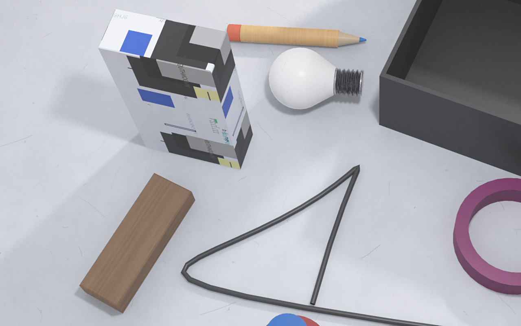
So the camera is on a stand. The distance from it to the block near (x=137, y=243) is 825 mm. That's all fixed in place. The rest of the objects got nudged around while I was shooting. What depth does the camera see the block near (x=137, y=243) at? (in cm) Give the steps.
Distance from the camera ~ 82.5 cm (as stated)
No estimate is needed, so the answer is 82.5 cm.
